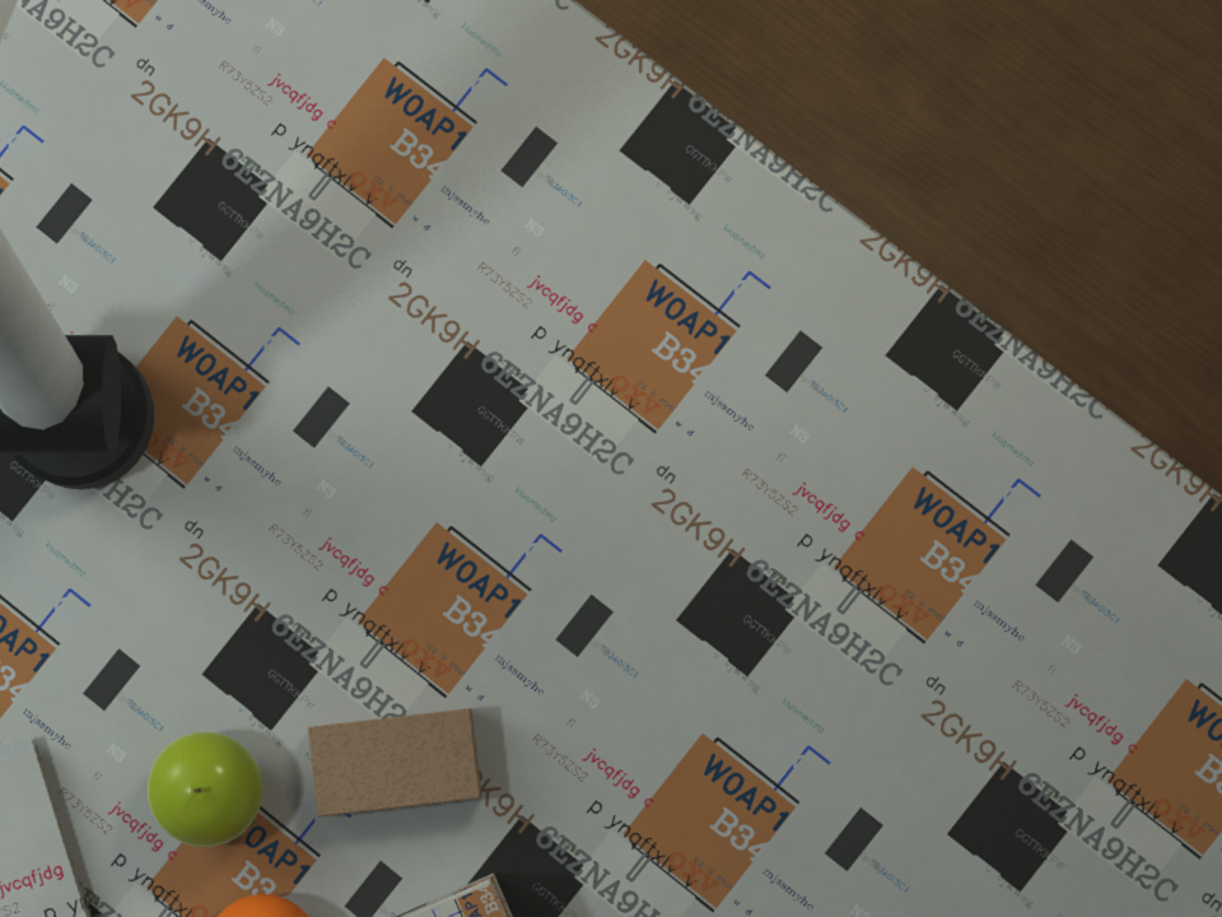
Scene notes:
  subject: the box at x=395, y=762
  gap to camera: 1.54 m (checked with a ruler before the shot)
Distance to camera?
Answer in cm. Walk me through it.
Distance from the camera ≈ 154.0 cm (as stated)
So the depth is 154.0 cm.
